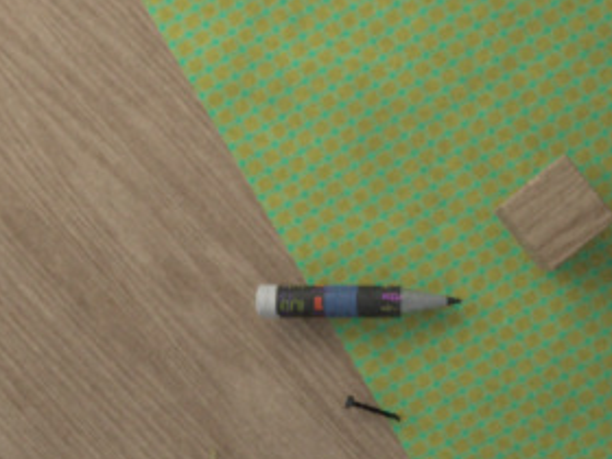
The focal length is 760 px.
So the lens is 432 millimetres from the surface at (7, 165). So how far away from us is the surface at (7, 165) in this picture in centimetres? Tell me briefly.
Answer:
That's given as 43.2 cm.
